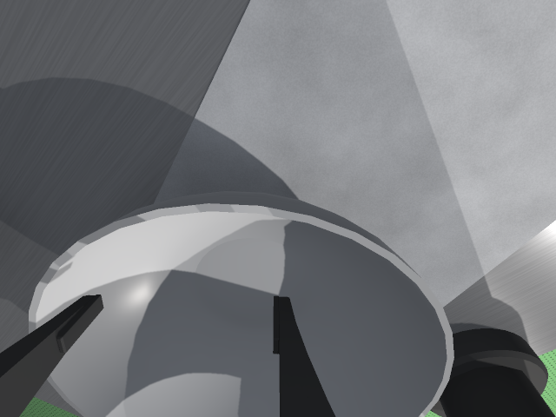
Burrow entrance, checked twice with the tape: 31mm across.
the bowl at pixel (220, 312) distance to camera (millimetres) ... 216
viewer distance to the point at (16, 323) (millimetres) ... 236
